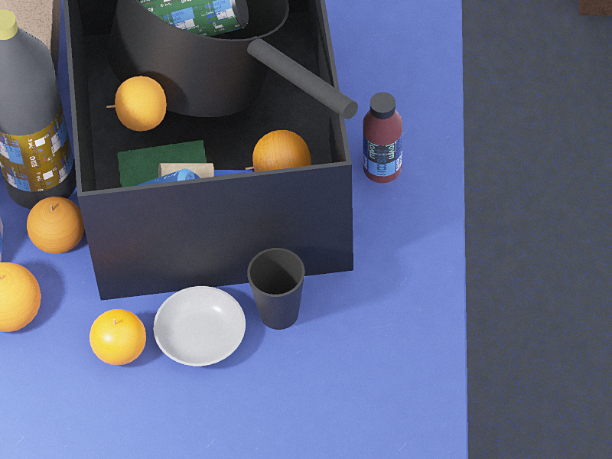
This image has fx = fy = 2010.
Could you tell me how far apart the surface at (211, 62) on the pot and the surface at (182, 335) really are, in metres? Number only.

0.32

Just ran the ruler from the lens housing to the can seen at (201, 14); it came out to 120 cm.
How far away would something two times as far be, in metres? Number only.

2.4

